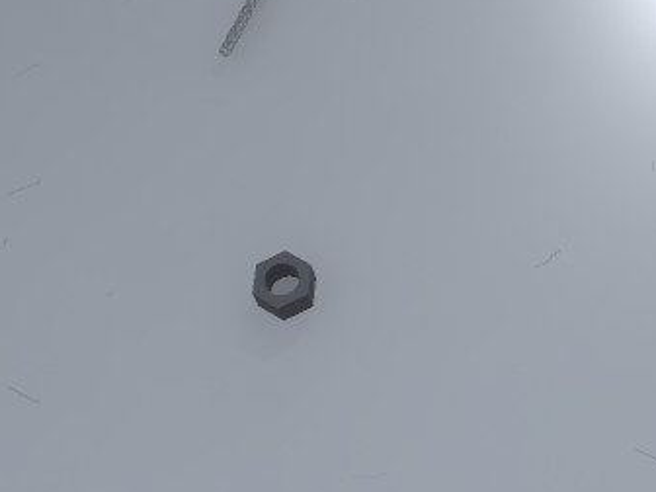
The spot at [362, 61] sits 14.4 in from the camera.
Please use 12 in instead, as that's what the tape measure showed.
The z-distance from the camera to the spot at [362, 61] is 12 in.
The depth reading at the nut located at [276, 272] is 10.8 in.
